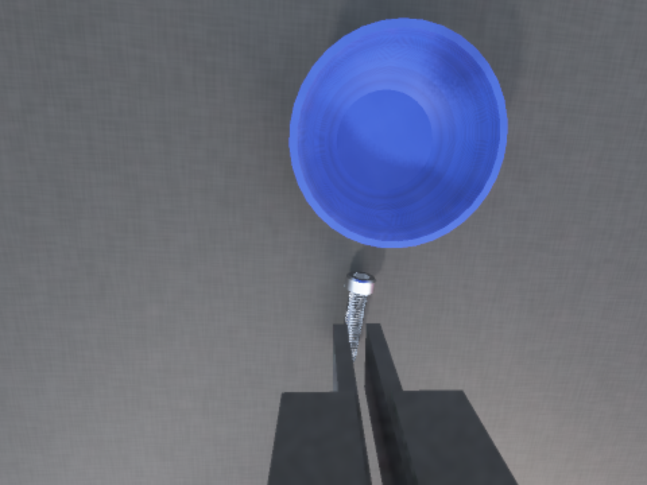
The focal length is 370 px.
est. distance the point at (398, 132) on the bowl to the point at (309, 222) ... 2.4 in.
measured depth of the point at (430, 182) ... 7 in.
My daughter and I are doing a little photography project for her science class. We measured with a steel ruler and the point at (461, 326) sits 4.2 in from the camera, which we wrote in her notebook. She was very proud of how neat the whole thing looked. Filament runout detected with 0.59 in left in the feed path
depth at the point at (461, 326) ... 4.2 in.
